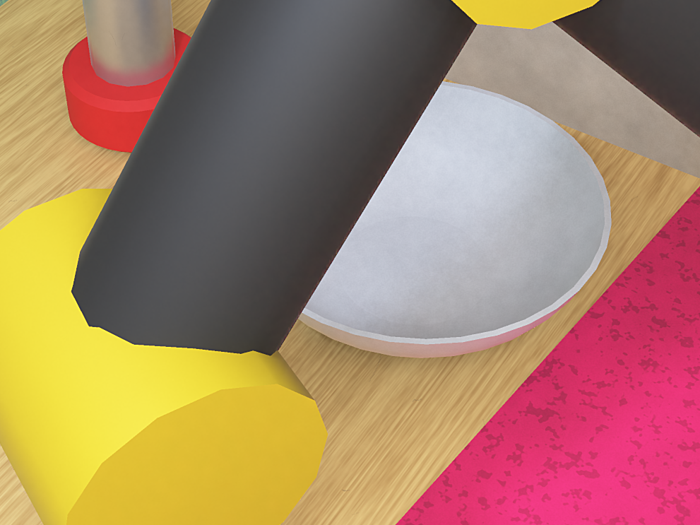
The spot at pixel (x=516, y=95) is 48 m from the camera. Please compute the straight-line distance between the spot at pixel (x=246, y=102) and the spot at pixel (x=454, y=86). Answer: 15.7 in.
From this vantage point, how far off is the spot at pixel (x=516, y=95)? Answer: 48 m can't be right. It looks like about 48.2 in.
